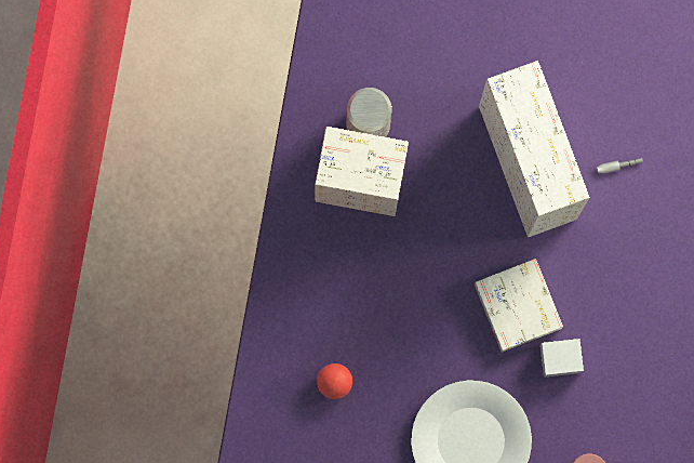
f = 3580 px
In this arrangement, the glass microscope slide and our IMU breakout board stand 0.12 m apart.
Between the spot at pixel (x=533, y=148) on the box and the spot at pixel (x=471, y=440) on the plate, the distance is 0.4 m.
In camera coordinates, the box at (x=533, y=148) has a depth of 4.1 m.
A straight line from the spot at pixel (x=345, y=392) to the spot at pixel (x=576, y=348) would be 0.3 m long.
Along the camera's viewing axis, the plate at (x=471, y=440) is 4.3 m out.
